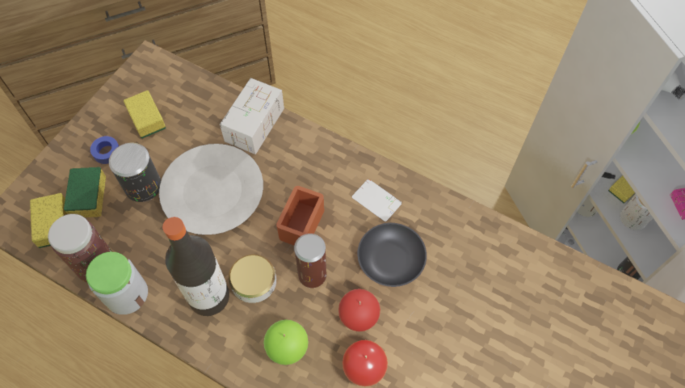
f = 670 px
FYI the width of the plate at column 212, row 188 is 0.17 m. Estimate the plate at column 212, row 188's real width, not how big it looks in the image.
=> 0.17 m
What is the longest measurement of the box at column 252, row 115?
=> 0.12 m
